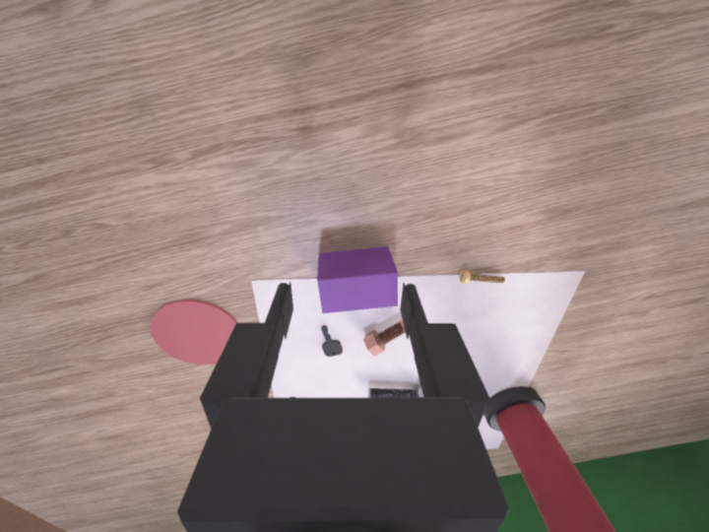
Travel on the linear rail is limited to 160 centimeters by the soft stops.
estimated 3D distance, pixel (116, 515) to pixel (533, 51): 93.8 centimeters
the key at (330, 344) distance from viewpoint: 37.1 centimeters
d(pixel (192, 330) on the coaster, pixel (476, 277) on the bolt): 32.7 centimeters
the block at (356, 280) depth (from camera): 26.7 centimeters
